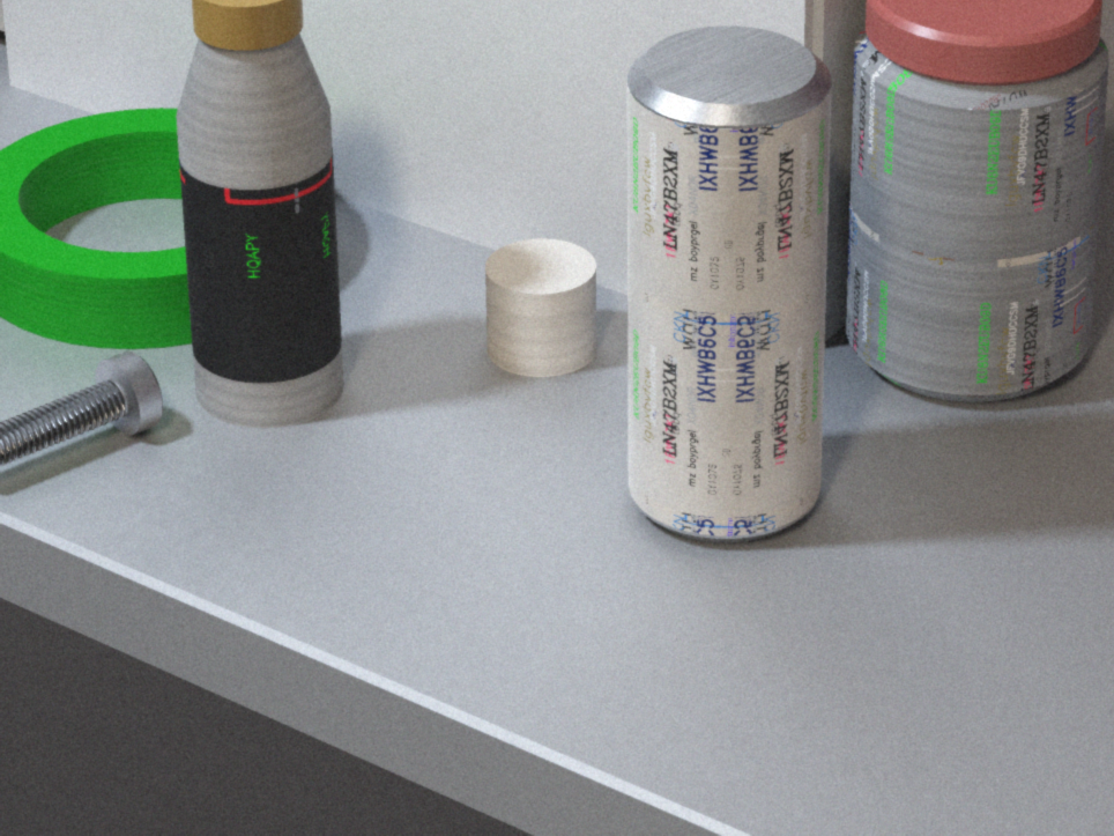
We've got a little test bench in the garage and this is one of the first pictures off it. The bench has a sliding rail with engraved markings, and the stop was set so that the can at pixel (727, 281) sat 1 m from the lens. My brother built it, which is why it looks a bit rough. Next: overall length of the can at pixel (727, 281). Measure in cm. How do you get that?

Depth ≈ 100.0 cm, as given
Edge pixels: (729, 26), (729, 541)
Apparent size = 541 - 26 = 515 px
Focal length ≈ 3880 px
Real size = depth * apparent size / focal length = 100.0 * 515 / 3880 = 13.3 cm
